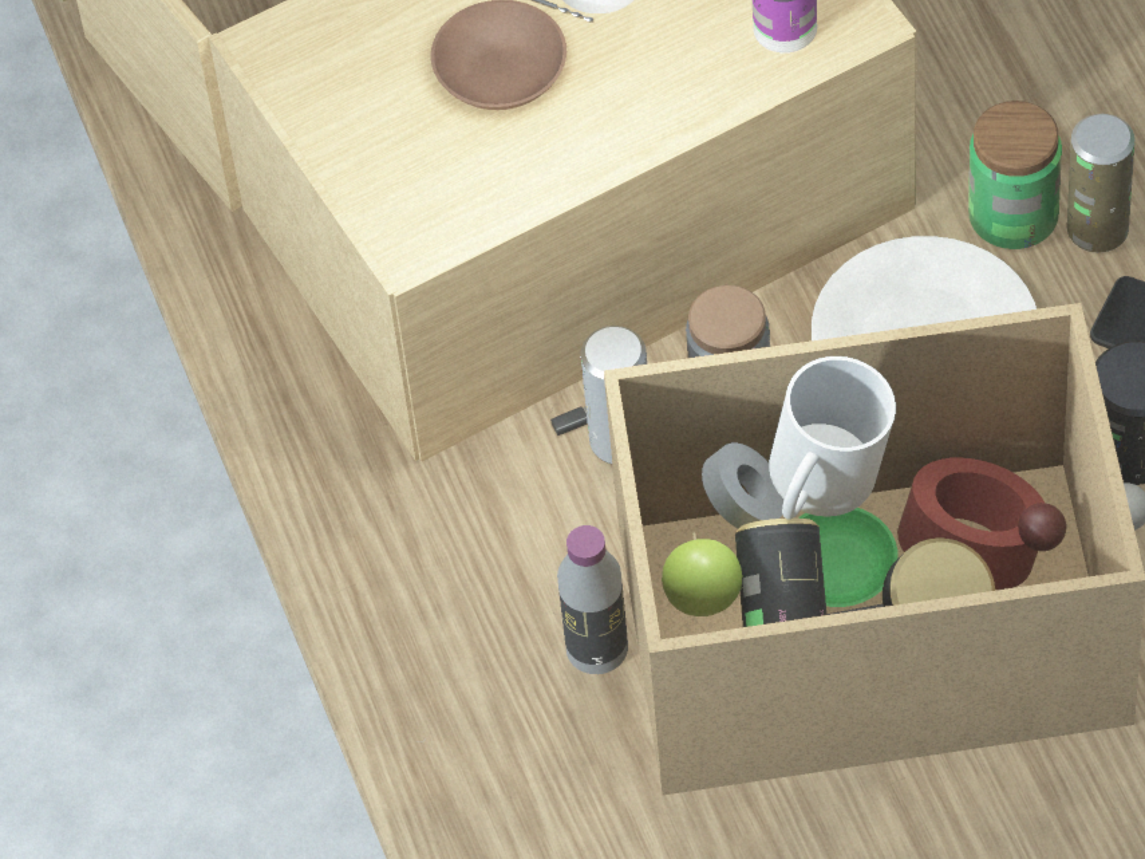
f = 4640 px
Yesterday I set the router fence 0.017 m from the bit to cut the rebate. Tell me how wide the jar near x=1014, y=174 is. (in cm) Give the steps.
Depth ≈ 388.5 cm
Endpoints: (970, 173), (1060, 176)
Size in the image = √((1060 - 970)² + (176 - 173)²) = 90 px
True size = depth · size in the image / focal length = 388.5 · 90 / 4640 = 7.5 cm
